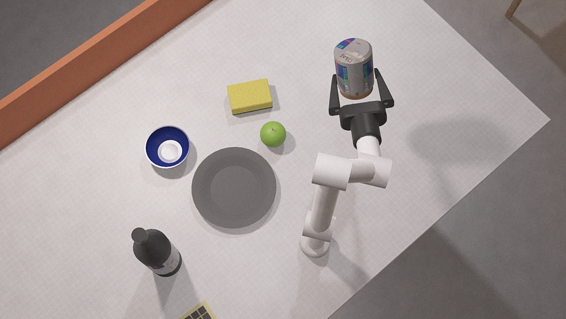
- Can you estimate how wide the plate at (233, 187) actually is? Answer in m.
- approx. 0.21 meters
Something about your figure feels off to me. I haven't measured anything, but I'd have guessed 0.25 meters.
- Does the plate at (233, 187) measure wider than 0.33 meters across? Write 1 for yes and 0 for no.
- 0
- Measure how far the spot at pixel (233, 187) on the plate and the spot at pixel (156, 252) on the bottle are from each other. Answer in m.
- approx. 0.32 meters
